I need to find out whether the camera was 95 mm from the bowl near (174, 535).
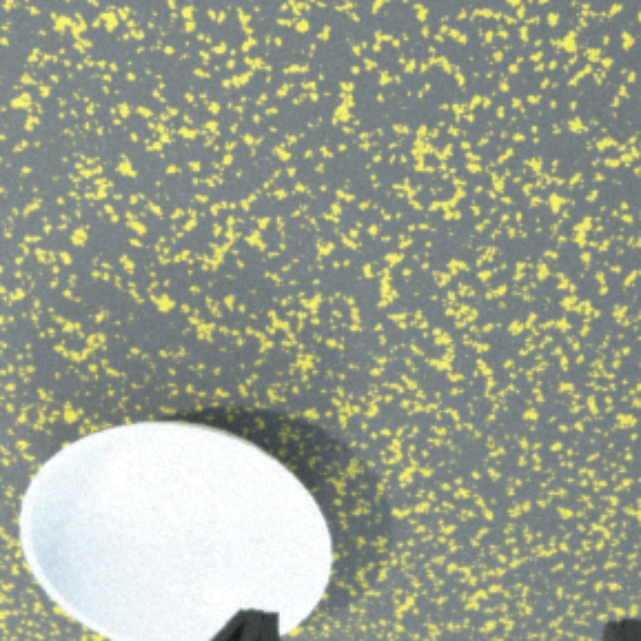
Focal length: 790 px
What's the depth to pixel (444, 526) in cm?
About 29.1cm.
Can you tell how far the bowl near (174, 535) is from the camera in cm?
About 29.8cm.
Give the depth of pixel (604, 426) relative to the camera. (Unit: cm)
About 26.4cm.
